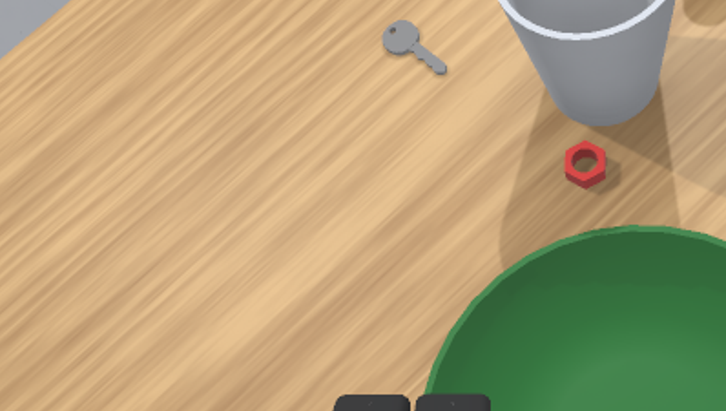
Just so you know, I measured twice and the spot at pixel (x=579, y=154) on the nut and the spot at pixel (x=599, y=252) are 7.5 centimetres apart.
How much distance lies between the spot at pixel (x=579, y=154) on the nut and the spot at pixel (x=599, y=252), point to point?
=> 7.5 centimetres
